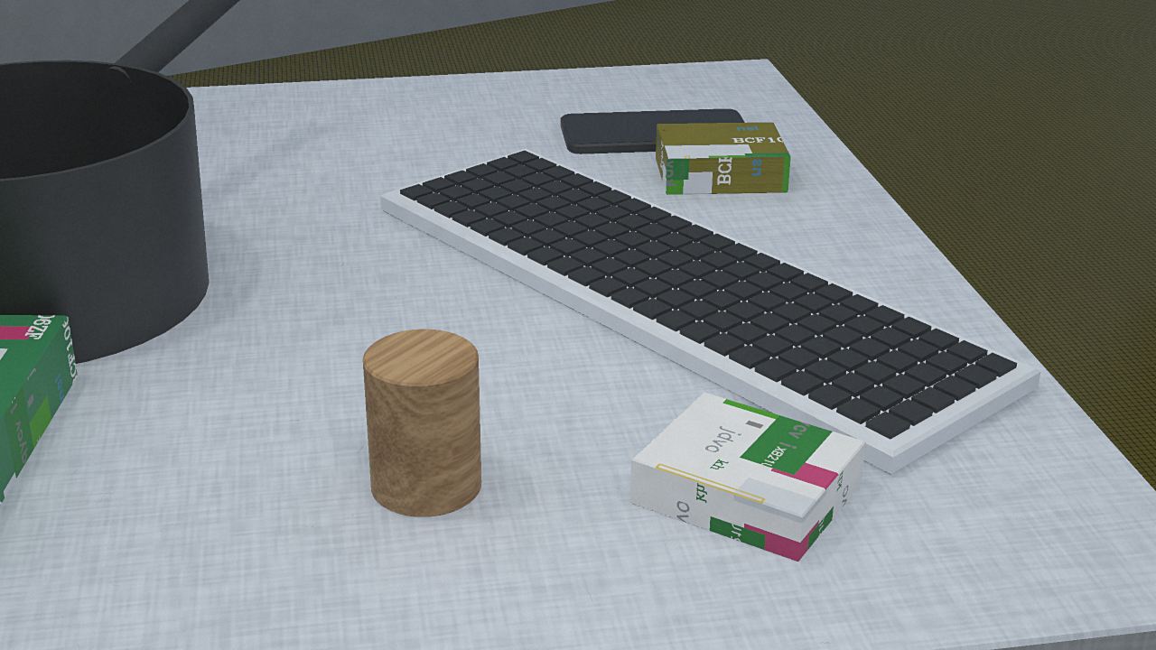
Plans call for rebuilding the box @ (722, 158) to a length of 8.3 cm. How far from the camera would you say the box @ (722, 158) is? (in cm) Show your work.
True span ≈ 9.5 cm
Endpoints: (656, 159), (790, 157)
Apparent span = √((790 - 656)² + (159 - 157)²) = 134 px
Focal length ≈ 1550 px
Depth = focal length × true span / apparent span = 1550 × 9.5 / 134 = 109.9 cm
